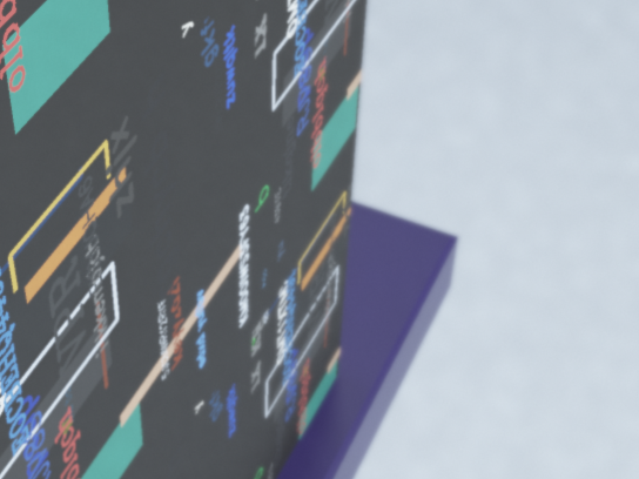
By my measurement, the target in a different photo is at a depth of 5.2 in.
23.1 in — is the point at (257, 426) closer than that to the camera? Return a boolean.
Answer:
True
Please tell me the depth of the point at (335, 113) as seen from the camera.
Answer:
13.7 in
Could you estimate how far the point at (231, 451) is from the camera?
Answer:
14.4 in
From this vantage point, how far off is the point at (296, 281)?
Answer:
14.5 in
